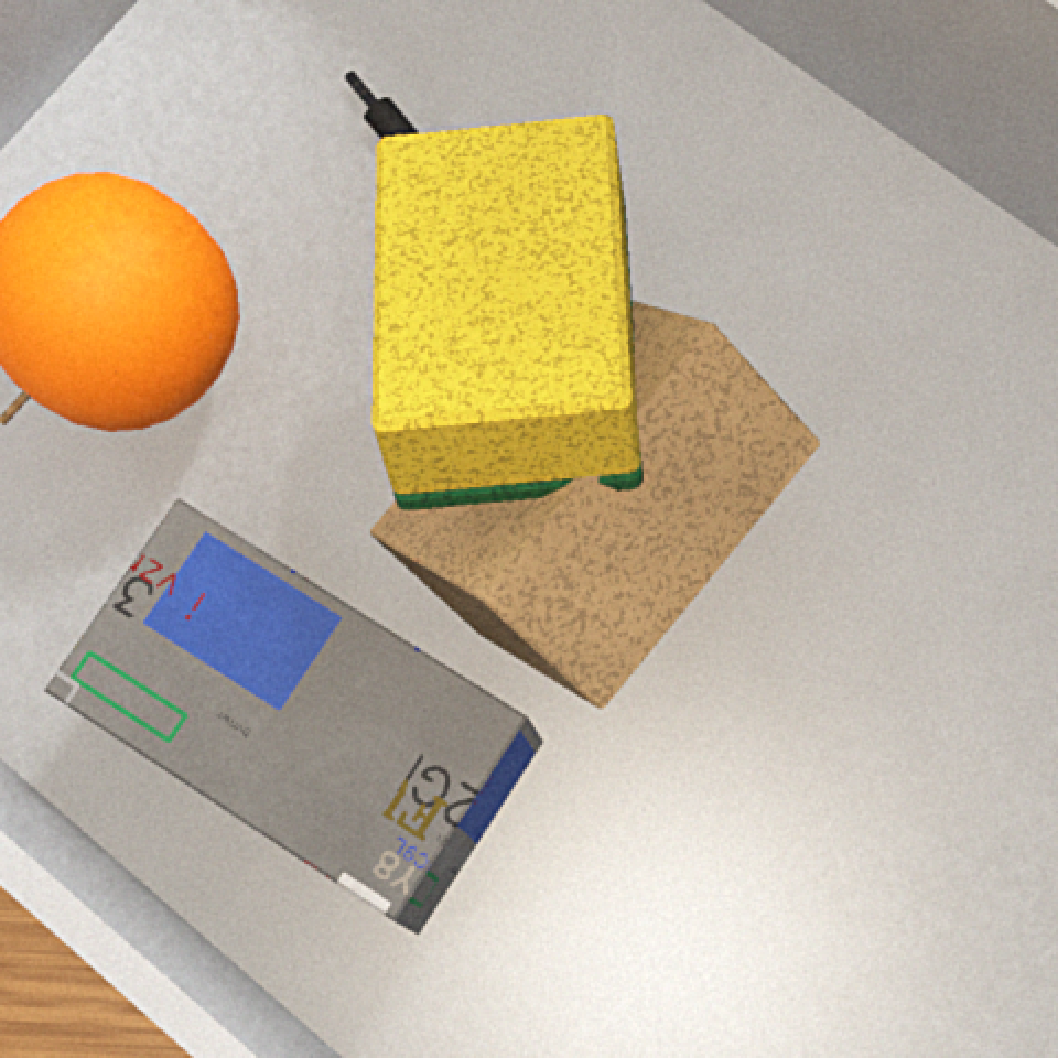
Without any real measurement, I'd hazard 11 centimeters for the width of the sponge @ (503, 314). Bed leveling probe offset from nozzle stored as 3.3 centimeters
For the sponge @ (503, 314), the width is 5.9 centimeters.
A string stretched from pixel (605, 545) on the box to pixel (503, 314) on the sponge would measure 5.9 centimeters.
